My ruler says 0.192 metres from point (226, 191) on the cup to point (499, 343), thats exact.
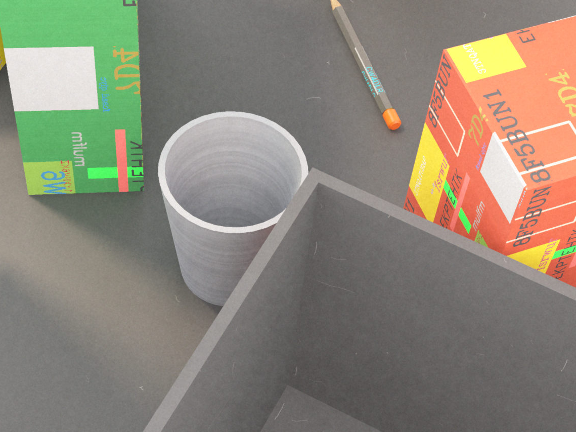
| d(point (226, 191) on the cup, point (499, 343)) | 0.192 metres |
